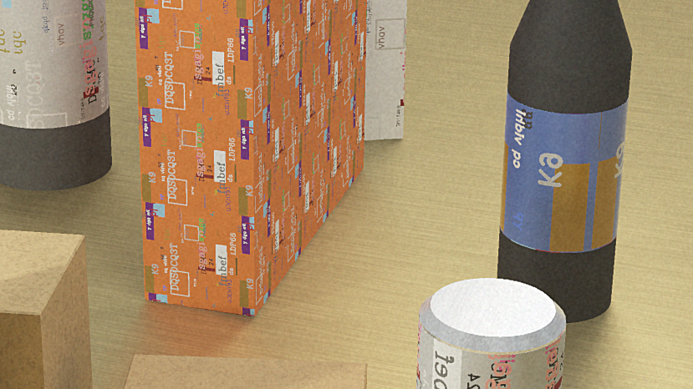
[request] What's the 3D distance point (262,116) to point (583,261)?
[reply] around 7 inches
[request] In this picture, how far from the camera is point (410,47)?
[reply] around 51.2 inches
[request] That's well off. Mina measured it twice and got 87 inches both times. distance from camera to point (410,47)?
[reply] 87 inches
